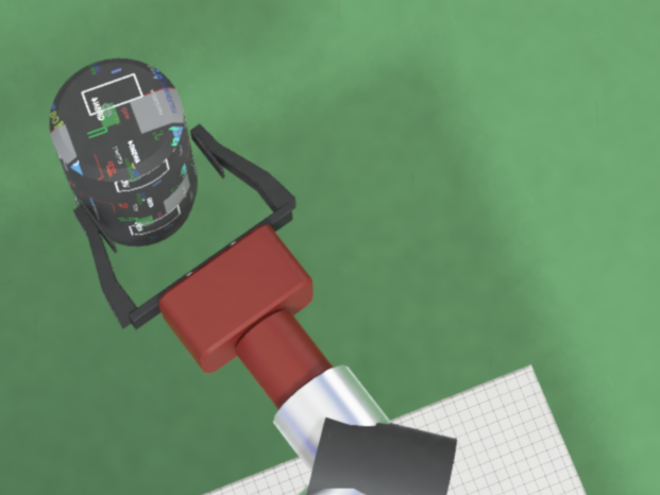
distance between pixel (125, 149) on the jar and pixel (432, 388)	916 mm
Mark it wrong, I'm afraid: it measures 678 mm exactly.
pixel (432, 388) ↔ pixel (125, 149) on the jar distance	678 mm
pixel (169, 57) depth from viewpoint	1569 mm
